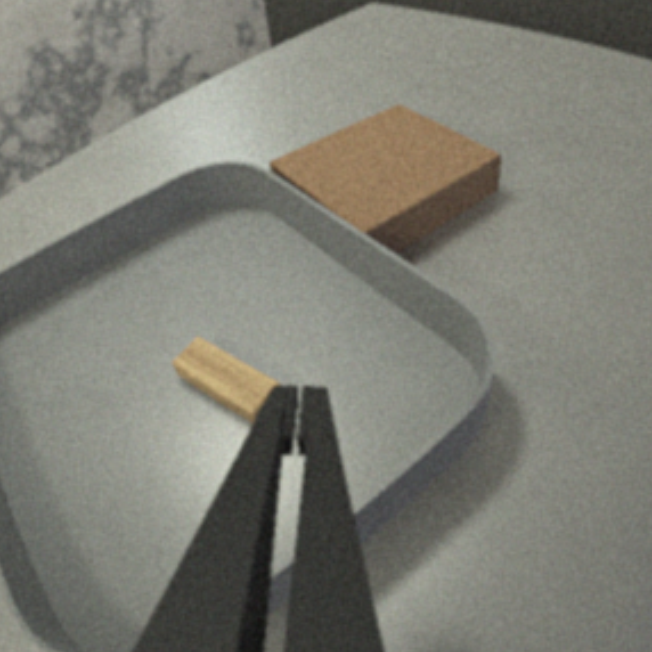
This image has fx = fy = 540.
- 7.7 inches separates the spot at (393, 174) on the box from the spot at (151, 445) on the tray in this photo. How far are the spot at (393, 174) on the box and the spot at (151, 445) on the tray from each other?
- 7.7 inches
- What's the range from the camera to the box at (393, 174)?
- 11.8 inches
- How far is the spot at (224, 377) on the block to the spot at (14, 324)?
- 5.9 inches
